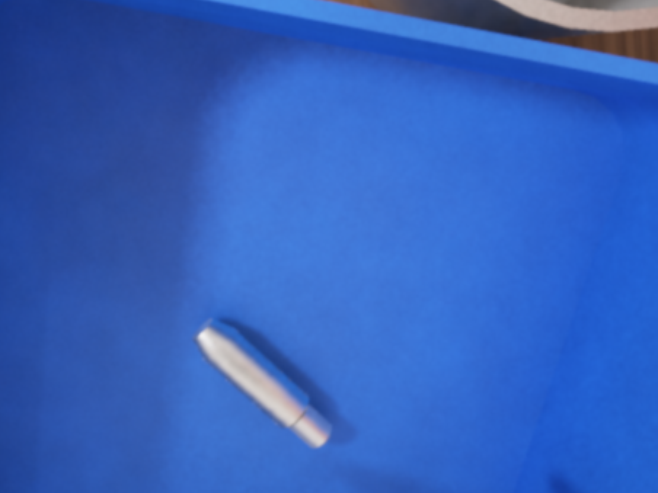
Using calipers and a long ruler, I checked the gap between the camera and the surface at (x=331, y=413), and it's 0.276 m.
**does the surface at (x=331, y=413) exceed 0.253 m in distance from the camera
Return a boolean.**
true

